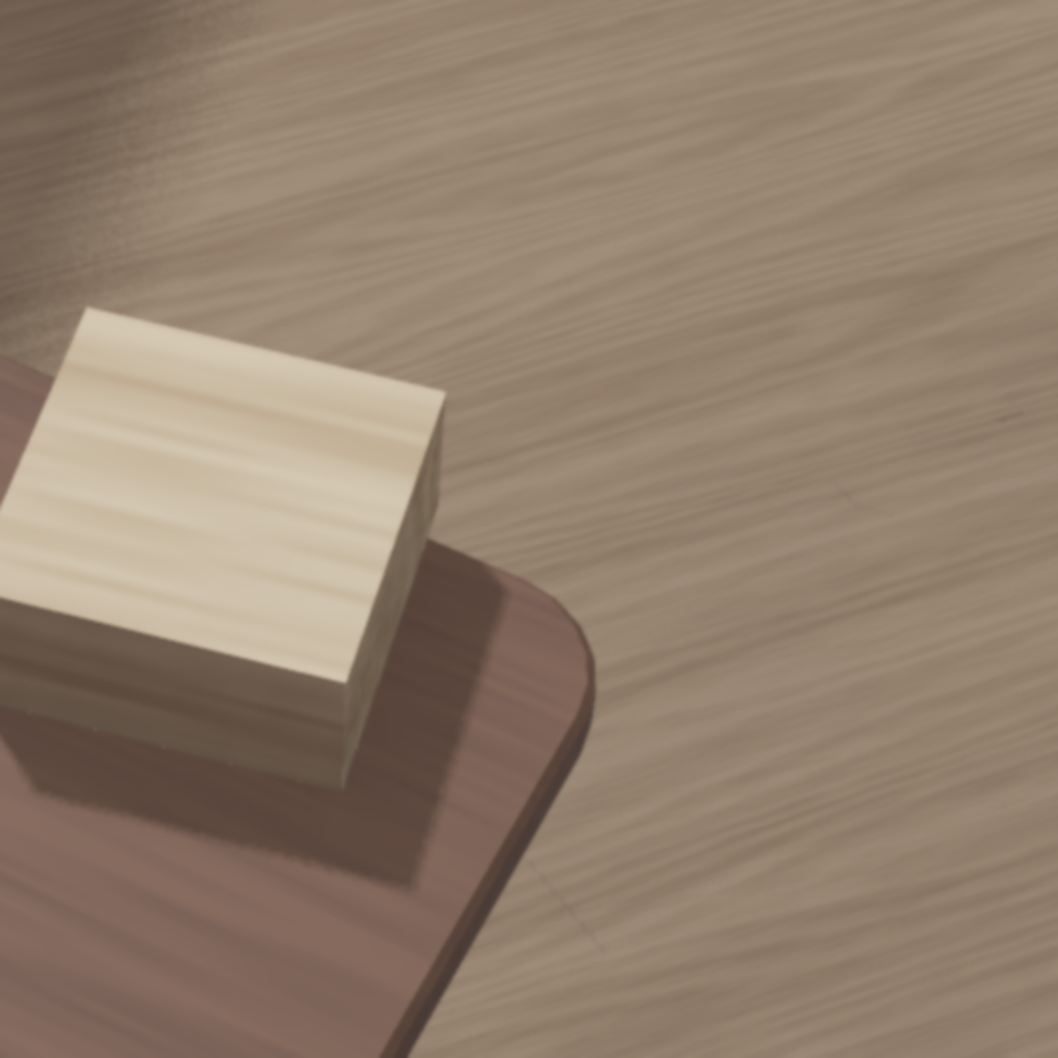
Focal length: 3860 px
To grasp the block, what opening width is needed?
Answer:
The block has a width of 43 mm.
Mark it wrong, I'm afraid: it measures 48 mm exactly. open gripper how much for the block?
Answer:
The physical width of the block comes out to 48 mm.
